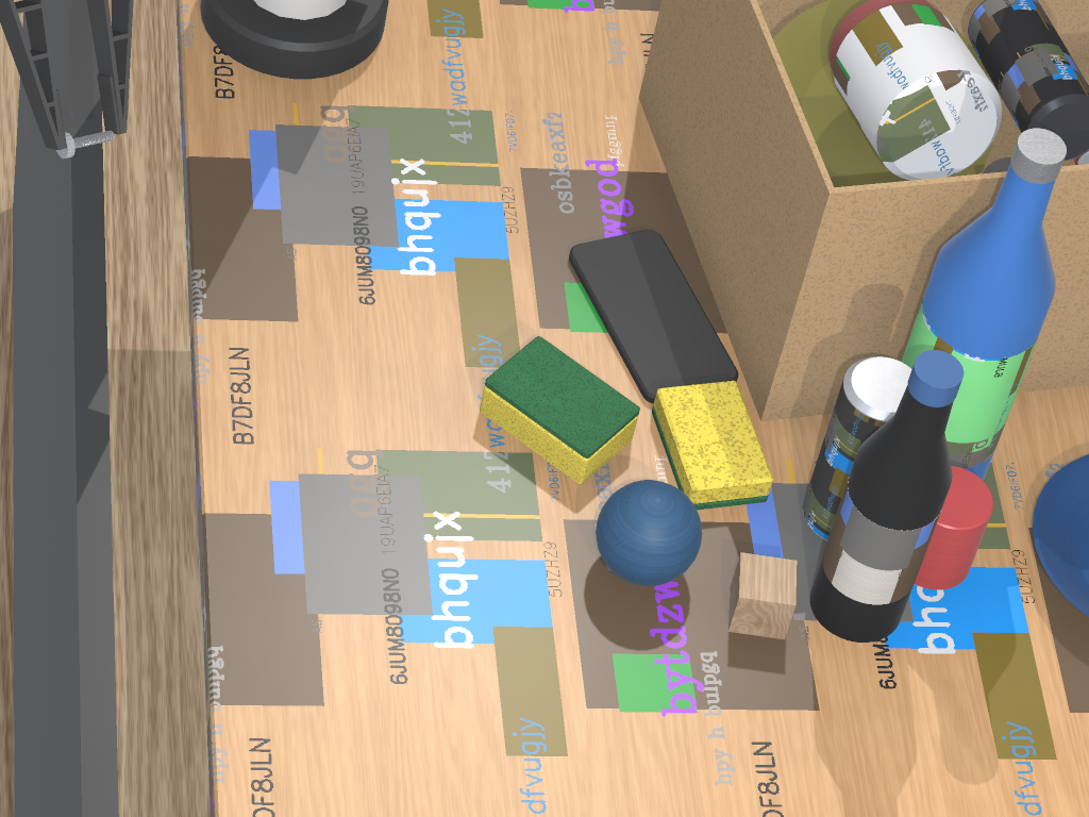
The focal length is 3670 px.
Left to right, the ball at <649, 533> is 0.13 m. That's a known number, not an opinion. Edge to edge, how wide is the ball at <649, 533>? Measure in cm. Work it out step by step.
Actual span ~ 13.0 cm (your figure)
So the width is 13.0 cm.
